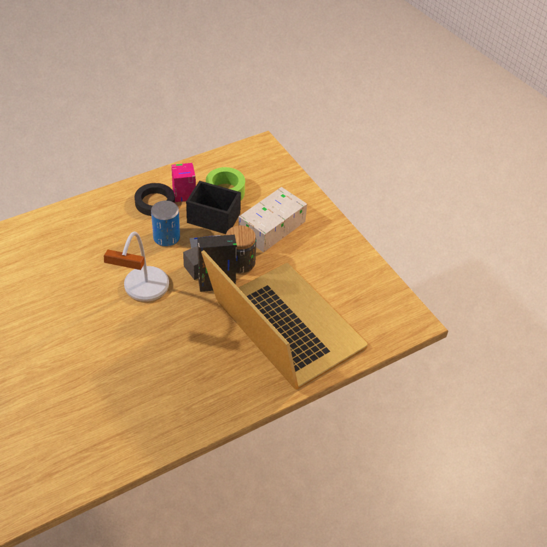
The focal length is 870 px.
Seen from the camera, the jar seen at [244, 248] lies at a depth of 225 cm.
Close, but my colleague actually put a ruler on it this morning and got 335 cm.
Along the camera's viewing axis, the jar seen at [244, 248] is 335 cm out.
